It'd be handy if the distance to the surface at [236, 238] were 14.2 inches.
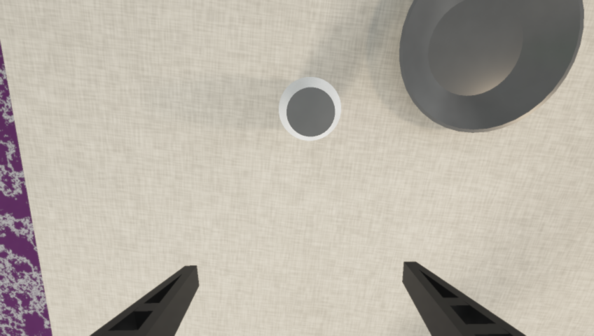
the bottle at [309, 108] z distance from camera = 6.3 inches
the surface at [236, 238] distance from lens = 12.2 inches
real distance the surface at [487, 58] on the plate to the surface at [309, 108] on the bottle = 7.9 inches
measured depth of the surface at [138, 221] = 12.1 inches
